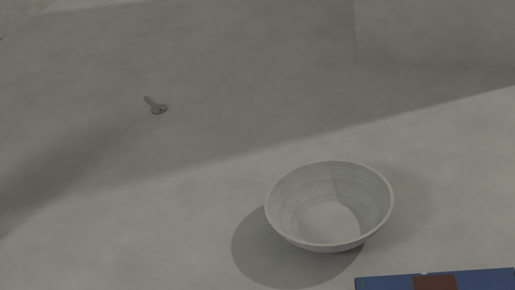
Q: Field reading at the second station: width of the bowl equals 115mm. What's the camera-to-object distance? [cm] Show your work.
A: Actual size = 11.5 cm (as stated)
Edge pixels: (266, 216), (393, 194)
Apparent size = sqrt((393 - 266)^2 + (216 - 194)^2) = 129 px
Focal length: about 710 px
Distance from the camera = focal length * actual size / apparent size = 710 * 11.5 / 129 = 63.3 cm
